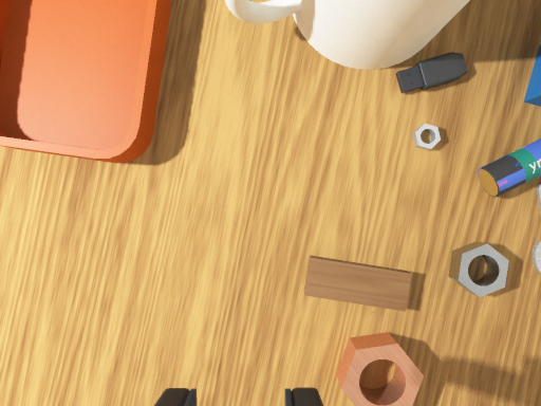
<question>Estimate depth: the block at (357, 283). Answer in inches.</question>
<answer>9.4 inches.</answer>
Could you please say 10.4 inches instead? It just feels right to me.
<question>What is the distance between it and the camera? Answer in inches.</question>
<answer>9.4 inches.</answer>
